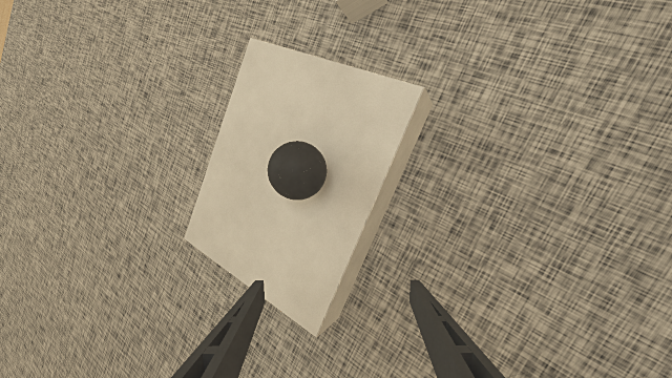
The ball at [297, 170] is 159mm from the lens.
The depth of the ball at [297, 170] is 159mm.
